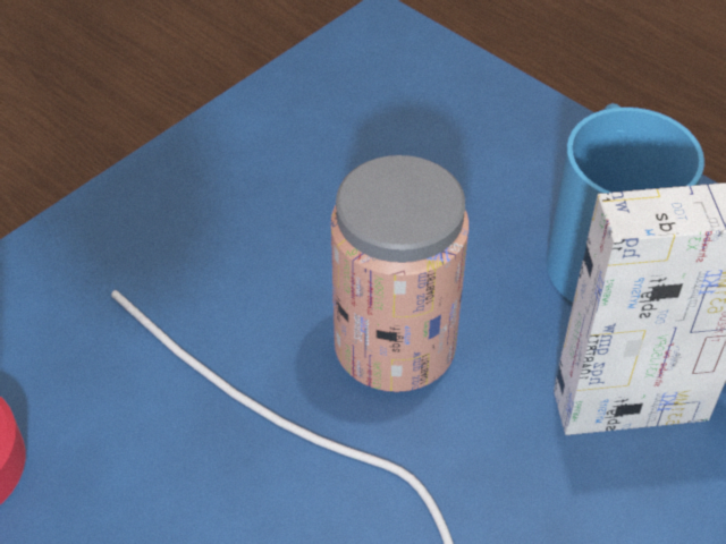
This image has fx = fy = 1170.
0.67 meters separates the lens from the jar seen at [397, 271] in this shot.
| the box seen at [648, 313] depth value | 0.655 meters. |
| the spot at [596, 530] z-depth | 0.704 meters. |
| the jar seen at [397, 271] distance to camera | 0.67 meters. |
